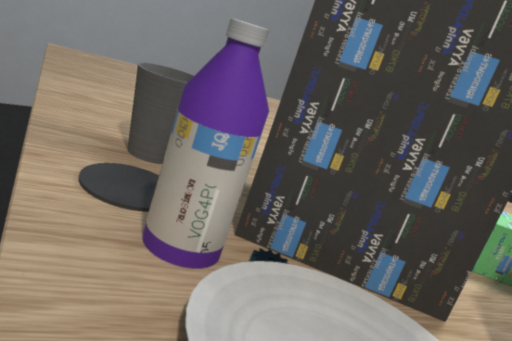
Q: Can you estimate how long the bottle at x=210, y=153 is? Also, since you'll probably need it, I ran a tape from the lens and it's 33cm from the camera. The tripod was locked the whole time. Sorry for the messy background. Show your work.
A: Depth ≈ 33.0 cm (your figure)
Opposite edges: (172, 263), (251, 24)
Apparent size = √((251 − 172)² + (263 − 24)²) = 252 px
Focal length ≈ 470 px
True size = depth × apparent size ÷ focal length = 33.0 × 252 ÷ 470 = 17.7 cm
